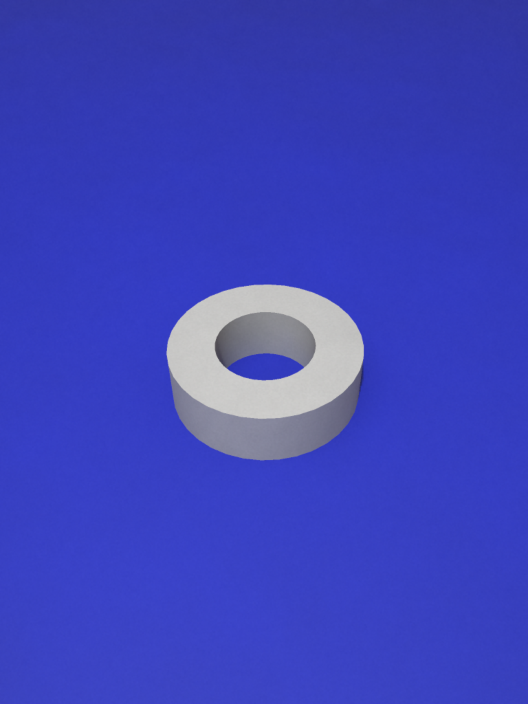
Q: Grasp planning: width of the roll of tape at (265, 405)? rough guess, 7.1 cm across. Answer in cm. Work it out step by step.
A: Depth ≈ 19.7 cm
Edges: (170, 372), (361, 372)
Apparent size = 361 − 170 = 191 px
Focal length ≈ 650 px
Physical size = depth × apparent size ÷ focal length = 19.7 × 191 ÷ 650 = 5.8 cm
